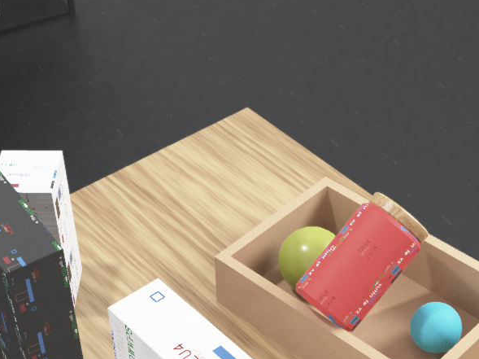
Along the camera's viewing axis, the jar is 115 cm out.
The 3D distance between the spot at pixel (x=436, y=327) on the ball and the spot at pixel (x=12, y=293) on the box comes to 48 cm.
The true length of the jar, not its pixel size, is 14 cm.
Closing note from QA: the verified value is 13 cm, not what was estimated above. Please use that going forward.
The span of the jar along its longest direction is 13 cm.
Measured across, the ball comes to 5 cm.
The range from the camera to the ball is 110 cm.
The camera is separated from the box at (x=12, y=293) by 89 cm.
